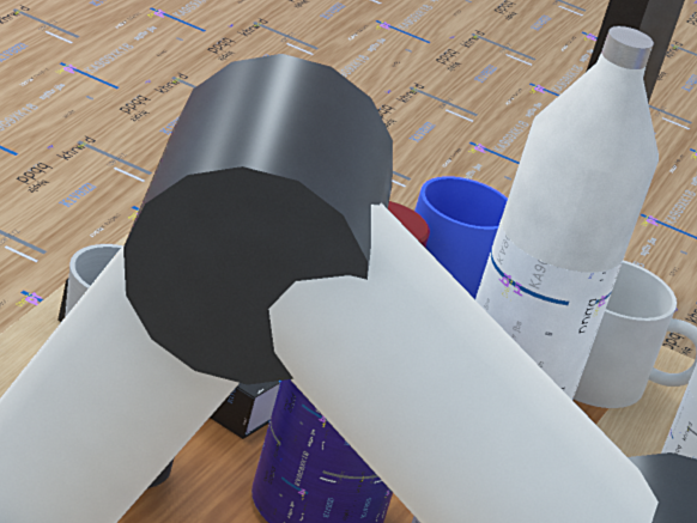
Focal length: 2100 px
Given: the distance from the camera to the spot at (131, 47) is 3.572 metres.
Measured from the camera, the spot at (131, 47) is 3.572 metres away.
